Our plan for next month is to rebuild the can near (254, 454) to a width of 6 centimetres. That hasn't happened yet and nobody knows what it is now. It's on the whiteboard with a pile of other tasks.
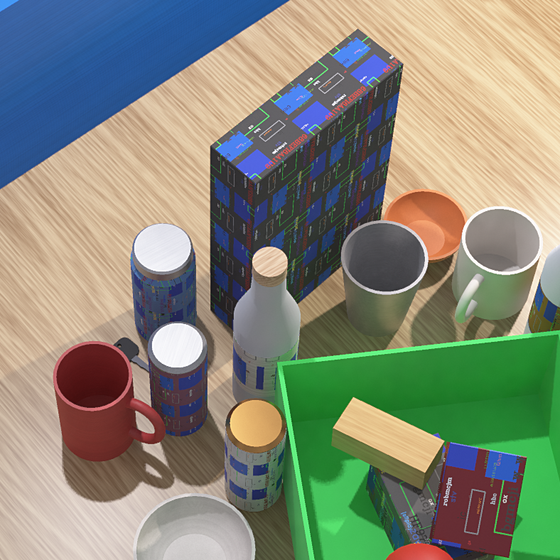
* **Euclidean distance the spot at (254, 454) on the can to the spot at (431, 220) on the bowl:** 39 centimetres
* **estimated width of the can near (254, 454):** 5 centimetres
